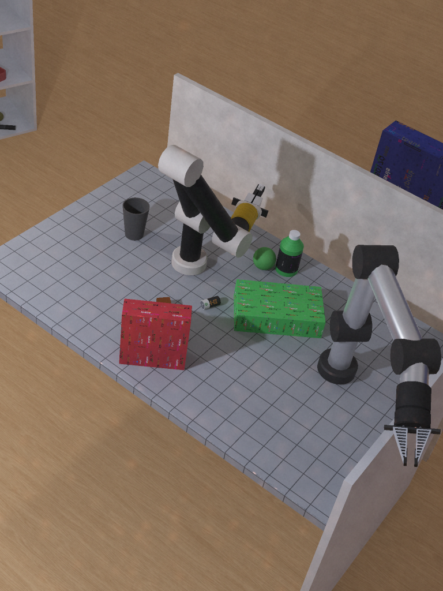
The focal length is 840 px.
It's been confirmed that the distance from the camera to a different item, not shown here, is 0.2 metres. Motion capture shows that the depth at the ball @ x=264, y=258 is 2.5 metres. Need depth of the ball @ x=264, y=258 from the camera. 2.5 metres
